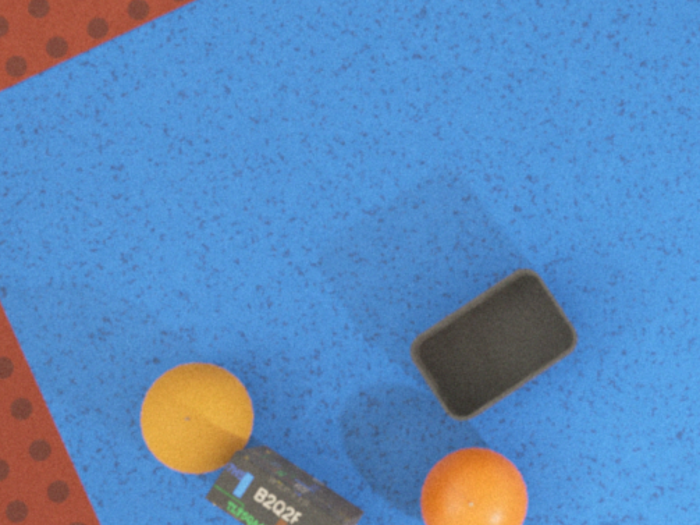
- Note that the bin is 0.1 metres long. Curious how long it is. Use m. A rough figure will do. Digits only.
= 0.1
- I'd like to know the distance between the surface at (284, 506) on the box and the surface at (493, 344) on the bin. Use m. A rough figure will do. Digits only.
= 0.2
